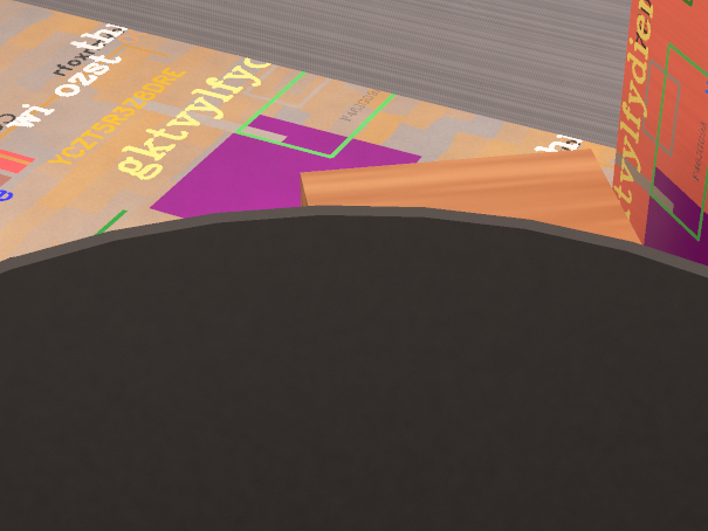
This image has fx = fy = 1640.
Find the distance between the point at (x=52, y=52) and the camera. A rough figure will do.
56 cm
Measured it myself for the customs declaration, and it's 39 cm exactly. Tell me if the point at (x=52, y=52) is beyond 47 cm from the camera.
Nope
